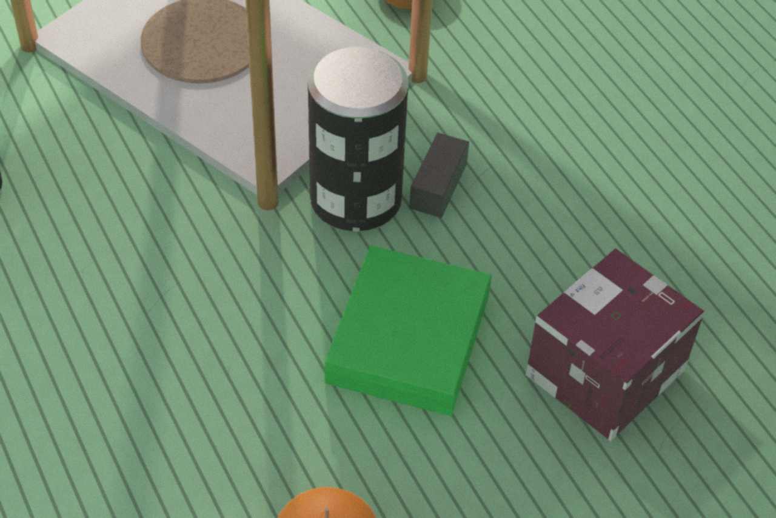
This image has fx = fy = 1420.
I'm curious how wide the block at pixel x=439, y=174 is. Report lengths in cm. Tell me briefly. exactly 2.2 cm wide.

Edge to edge, the block at pixel x=439, y=174 spans 2.2 cm.

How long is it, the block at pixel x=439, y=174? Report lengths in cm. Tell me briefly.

The longest visible dimension of the block at pixel x=439, y=174 is 4.7 cm.

